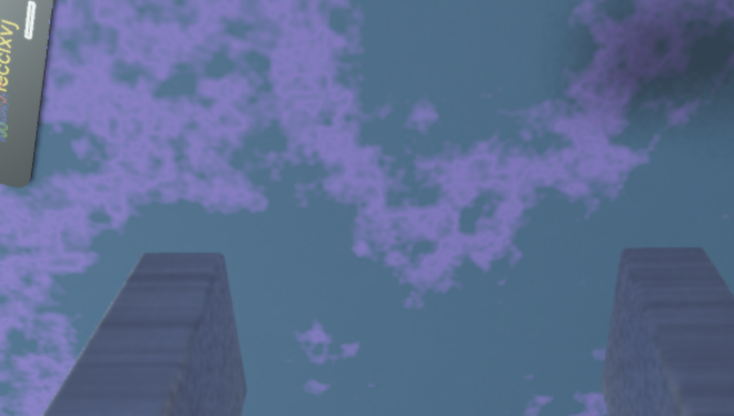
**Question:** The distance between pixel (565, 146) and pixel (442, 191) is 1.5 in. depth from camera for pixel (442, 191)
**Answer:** approx. 9.3 in

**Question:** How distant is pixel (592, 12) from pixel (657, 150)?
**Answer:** approx. 1.8 in

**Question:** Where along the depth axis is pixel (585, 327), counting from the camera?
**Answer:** approx. 10.2 in

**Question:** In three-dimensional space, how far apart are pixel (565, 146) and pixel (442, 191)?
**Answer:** 1.5 in

